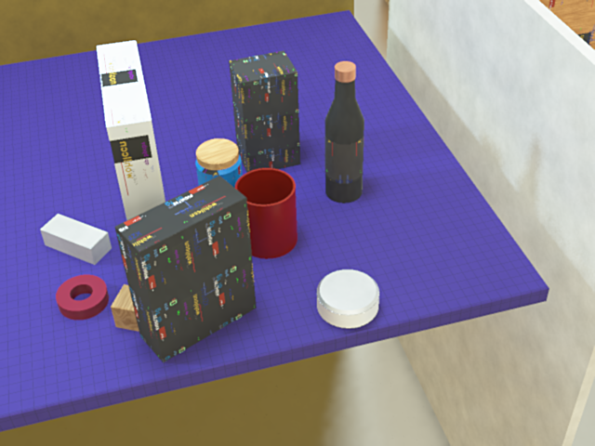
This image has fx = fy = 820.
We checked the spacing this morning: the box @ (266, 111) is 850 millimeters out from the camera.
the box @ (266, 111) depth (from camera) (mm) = 850
